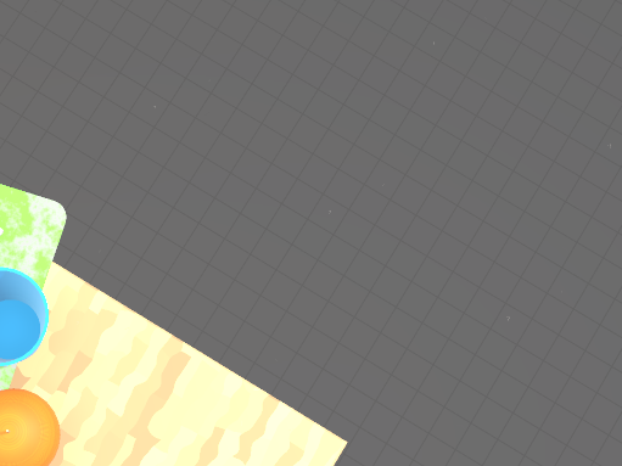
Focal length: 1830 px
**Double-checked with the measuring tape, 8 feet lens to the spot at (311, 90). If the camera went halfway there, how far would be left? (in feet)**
4

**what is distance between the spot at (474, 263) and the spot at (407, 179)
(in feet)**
0.5

